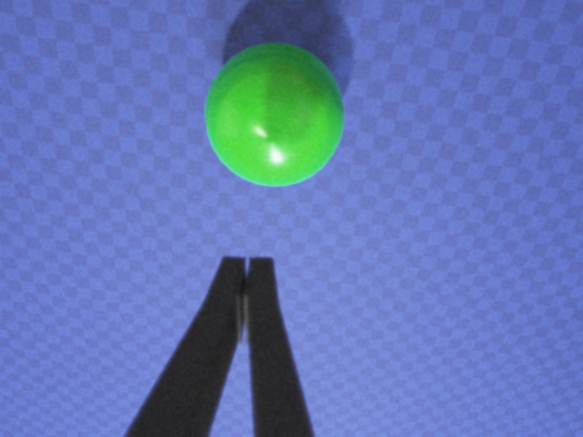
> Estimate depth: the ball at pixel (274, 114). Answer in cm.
15.2 centimeters
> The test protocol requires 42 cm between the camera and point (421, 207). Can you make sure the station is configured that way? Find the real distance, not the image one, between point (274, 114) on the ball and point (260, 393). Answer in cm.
10.1 centimeters
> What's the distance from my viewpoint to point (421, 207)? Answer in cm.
23 centimeters
